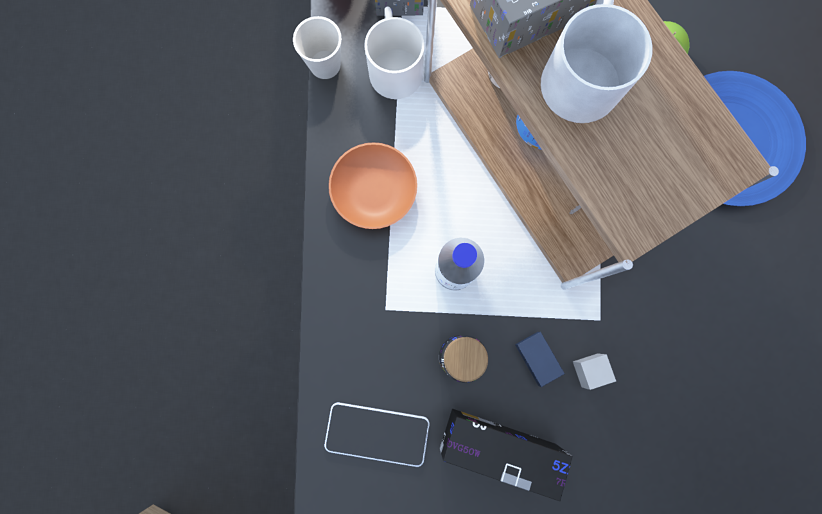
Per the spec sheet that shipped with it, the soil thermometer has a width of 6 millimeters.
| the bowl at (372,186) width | 134 millimeters. |
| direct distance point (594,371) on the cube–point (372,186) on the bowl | 430 millimeters. |
